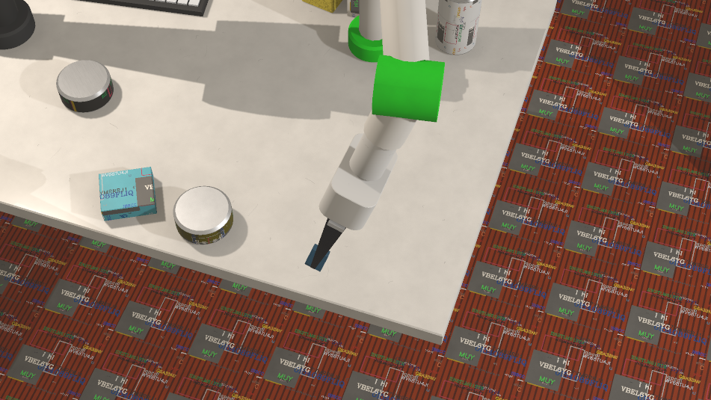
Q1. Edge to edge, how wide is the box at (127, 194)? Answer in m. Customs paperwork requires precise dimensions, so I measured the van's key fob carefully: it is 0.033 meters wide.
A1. Roughly 0.08 meters.

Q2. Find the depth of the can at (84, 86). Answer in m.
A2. Maybe 1.64 meters.

